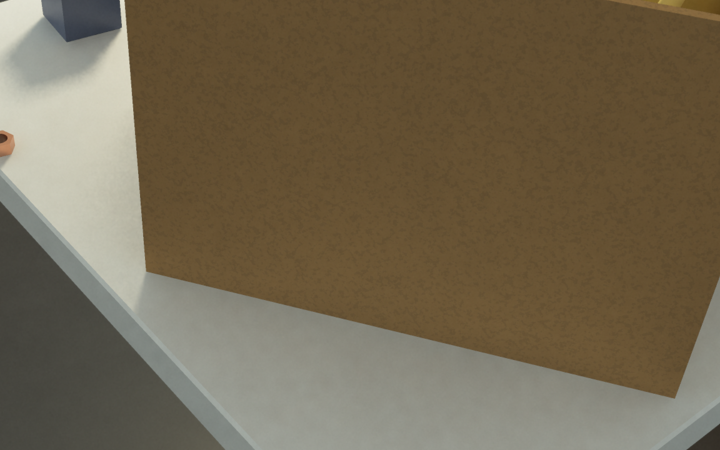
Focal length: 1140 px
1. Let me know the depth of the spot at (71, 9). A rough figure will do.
0.81 metres
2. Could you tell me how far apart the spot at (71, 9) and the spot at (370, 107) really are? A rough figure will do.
0.36 metres
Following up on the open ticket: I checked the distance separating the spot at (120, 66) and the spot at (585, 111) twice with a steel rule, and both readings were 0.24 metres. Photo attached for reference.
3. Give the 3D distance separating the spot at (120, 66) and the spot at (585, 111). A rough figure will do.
0.24 metres
